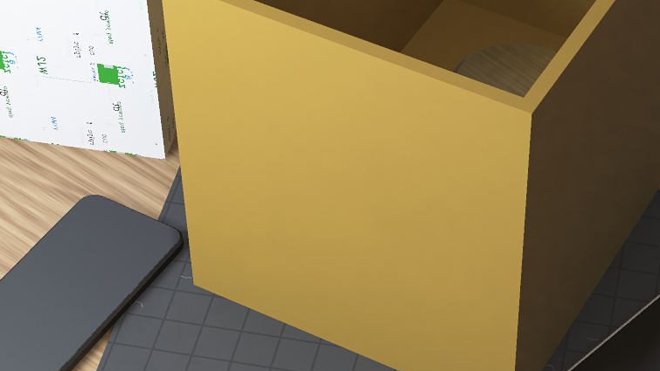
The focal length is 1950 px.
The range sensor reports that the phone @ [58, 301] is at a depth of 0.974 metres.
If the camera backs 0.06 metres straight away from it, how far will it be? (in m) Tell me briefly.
That comes to 1.034 metres.
